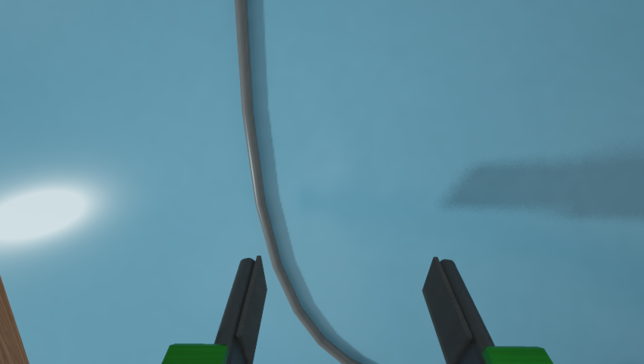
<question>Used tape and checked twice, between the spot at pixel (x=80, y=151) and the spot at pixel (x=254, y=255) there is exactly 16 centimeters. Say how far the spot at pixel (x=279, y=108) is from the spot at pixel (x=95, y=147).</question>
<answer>~15.1 centimeters</answer>
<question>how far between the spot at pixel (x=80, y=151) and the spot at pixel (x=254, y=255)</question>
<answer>16 centimeters</answer>
